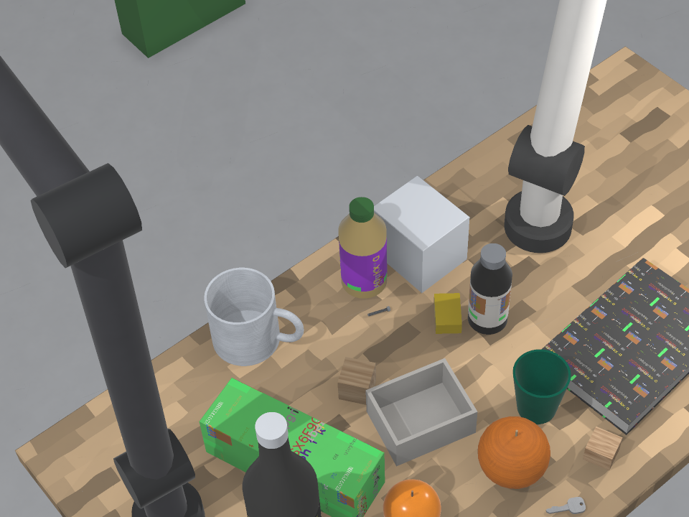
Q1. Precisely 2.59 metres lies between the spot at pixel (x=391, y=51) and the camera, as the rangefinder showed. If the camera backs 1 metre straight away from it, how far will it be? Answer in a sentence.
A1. It works out to 3.59 metres.

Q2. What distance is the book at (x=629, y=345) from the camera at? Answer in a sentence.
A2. The range from the camera to the book at (x=629, y=345) is 1.35 metres.

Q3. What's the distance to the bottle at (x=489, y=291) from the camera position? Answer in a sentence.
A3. In camera coordinates, the bottle at (x=489, y=291) has a depth of 1.33 metres.

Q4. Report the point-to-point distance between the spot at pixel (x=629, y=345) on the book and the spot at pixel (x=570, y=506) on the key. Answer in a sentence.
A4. The direct distance between the spot at pixel (x=629, y=345) on the book and the spot at pixel (x=570, y=506) on the key works out to 0.19 metres.

